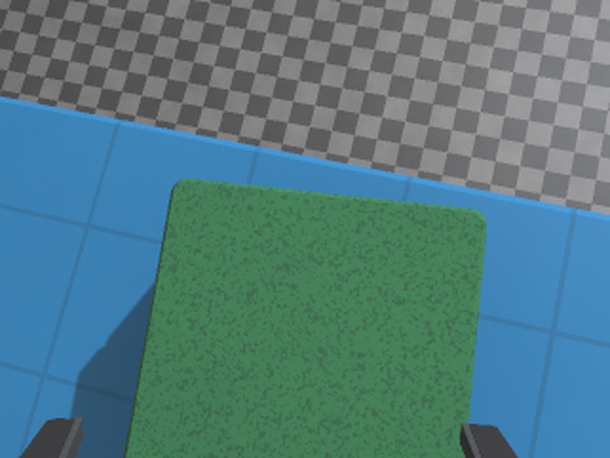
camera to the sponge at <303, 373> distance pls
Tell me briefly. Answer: The sponge at <303, 373> sits 18.1 centimetres from the camera.
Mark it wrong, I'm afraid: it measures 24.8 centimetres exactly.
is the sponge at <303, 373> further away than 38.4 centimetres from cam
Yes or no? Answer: no
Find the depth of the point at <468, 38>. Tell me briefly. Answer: The camera is separated from the point at <468, 38> by 148.9 centimetres.
